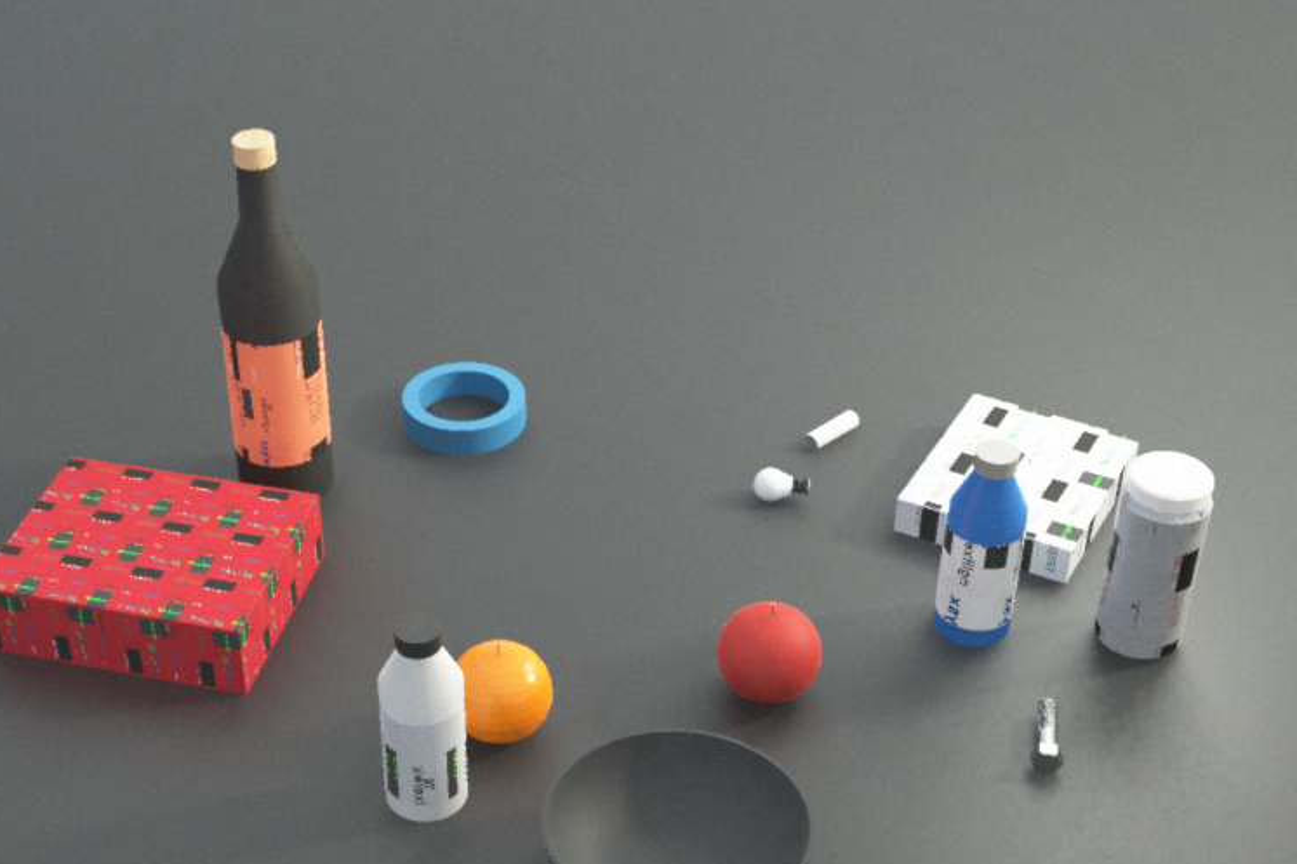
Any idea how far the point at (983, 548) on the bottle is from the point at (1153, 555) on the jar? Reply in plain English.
approx 0.4 feet
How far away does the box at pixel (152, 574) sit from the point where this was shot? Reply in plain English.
4.9 feet.
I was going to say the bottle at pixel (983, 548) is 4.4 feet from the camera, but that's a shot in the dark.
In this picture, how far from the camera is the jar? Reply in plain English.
Depth: 4.7 feet.
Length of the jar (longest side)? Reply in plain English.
About 0.5 feet, I think.
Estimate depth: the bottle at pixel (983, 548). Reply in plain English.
Looks like 4.8 feet.
